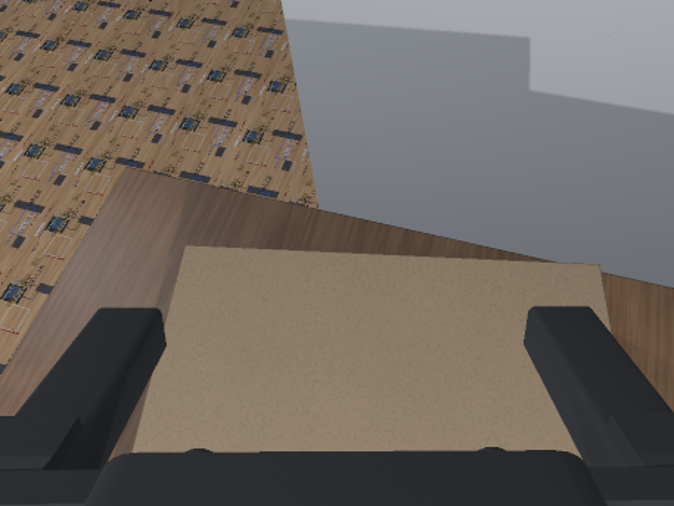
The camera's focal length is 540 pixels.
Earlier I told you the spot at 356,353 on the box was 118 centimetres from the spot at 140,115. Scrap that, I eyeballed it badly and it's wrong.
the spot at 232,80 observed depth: 157.6 centimetres.
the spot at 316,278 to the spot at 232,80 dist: 141.5 centimetres.
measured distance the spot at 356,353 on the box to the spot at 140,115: 145.2 centimetres.
